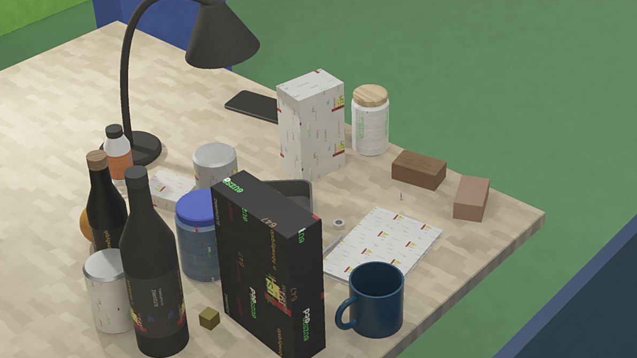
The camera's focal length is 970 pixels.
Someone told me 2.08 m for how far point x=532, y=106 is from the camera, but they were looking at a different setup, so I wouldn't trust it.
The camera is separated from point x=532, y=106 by 3.47 m.
